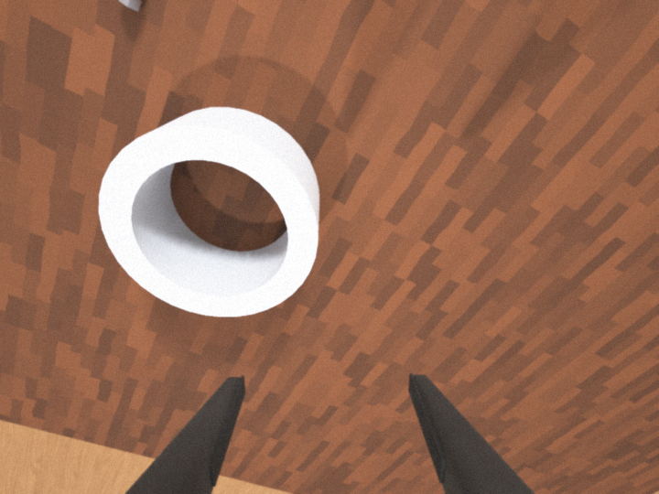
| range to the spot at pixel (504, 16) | 0.17 m |
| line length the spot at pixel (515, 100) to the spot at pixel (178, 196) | 0.2 m |
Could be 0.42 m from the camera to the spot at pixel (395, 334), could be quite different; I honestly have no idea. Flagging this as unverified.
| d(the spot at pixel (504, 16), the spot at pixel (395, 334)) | 0.21 m |
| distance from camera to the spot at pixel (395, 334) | 0.27 m |
